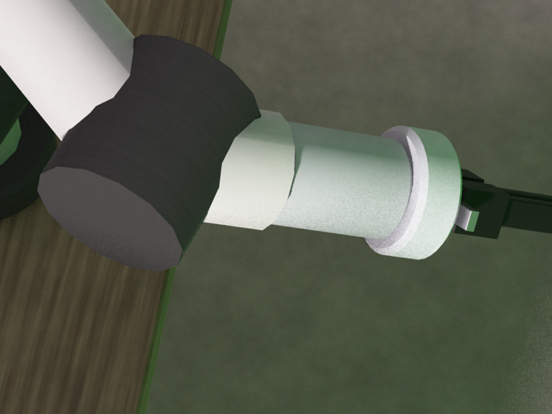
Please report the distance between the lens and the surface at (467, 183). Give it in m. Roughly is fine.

It's 1.3 m away.

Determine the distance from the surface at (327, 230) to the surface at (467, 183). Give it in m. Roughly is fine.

Looks like 0.1 m.

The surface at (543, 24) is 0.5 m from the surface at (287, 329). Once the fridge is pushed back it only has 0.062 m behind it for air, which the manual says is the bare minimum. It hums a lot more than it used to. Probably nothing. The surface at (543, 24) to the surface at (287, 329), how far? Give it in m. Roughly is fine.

According to the information above, 0.5 m.

